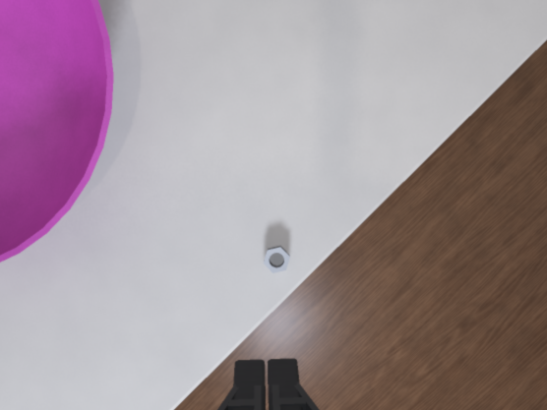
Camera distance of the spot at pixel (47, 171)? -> 21.1 cm
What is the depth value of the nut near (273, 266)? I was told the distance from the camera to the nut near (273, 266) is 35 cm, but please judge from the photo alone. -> 21.2 cm
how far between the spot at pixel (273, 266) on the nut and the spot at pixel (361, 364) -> 108.5 cm
